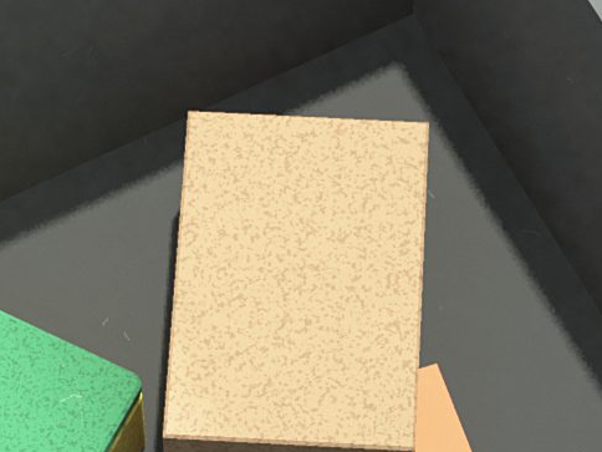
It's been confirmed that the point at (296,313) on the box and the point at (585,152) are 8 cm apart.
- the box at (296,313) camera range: 81 cm
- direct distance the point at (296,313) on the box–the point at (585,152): 8 cm
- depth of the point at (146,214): 87 cm
